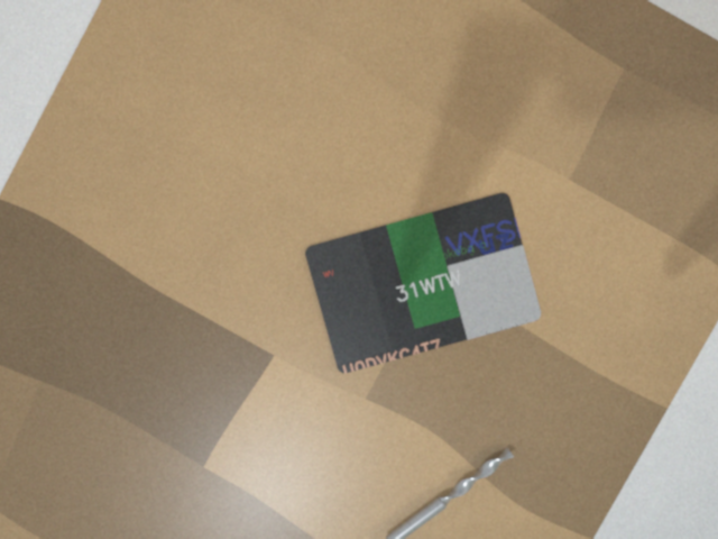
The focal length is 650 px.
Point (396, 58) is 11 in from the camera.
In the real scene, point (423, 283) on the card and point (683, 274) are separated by 5 in, point to point.
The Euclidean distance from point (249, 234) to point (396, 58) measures 4 in.
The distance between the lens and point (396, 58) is 11 in.
